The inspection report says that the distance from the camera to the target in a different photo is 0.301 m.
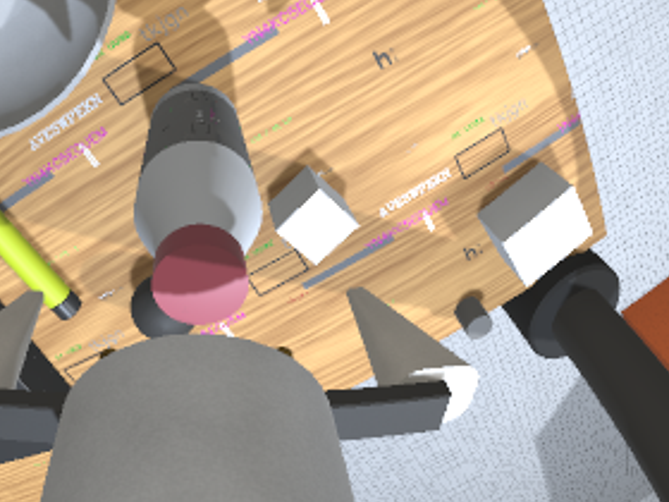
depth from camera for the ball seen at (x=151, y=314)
0.31 m.
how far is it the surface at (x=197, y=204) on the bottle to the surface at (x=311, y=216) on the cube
0.13 m.
